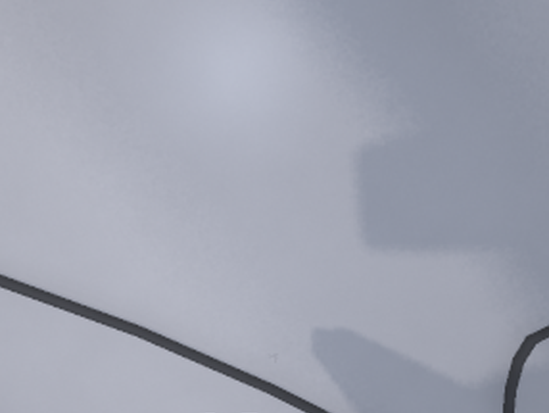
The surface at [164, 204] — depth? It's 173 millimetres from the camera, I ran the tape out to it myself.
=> 173 millimetres
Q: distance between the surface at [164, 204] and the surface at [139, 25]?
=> About 54 millimetres
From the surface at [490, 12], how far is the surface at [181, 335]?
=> About 143 millimetres
